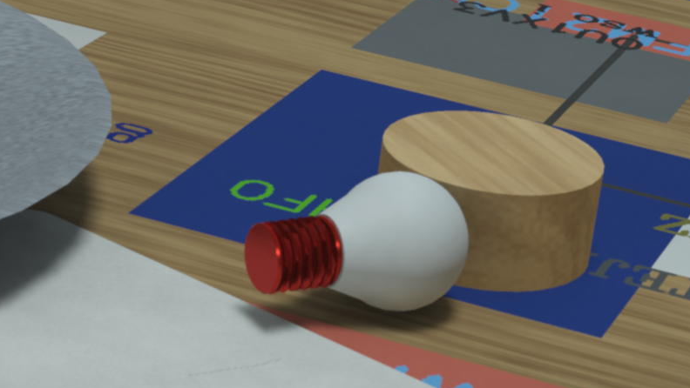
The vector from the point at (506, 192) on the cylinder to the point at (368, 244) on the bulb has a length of 46 mm.
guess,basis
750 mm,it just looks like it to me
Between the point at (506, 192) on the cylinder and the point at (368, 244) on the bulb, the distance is 46 mm.
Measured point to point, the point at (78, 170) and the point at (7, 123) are 57 mm apart.
